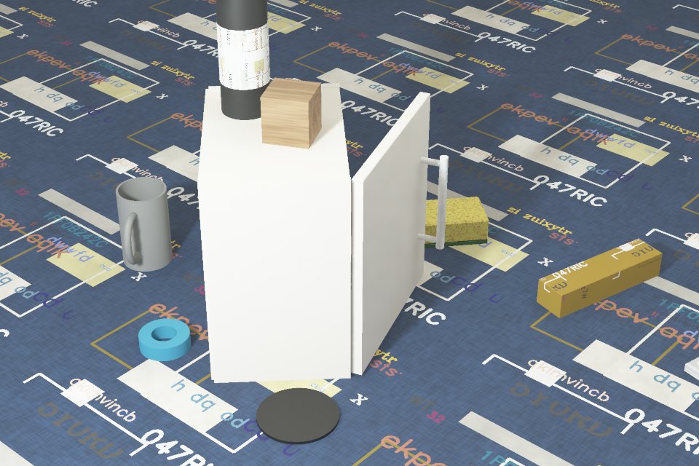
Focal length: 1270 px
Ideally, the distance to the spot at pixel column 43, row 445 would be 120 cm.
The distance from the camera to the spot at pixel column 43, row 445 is 144 cm.
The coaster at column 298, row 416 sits 148 cm from the camera.
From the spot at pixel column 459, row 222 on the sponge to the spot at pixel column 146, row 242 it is 43 cm.
